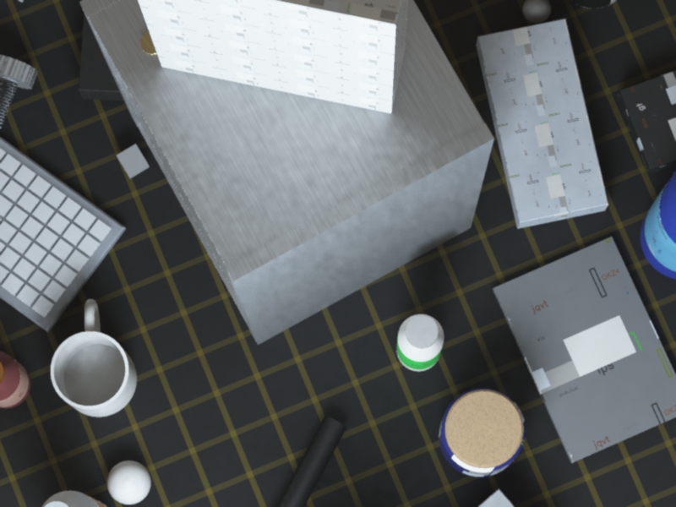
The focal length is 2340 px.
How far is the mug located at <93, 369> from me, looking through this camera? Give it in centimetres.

233 cm

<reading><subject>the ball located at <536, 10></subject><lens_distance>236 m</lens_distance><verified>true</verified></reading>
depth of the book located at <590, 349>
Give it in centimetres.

232 cm

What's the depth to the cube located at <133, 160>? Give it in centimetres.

234 cm

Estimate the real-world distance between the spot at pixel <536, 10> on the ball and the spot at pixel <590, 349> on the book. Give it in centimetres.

35 cm

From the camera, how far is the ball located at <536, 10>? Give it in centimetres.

Roughly 236 cm. The 236 m figure must have the wrong number or unit.

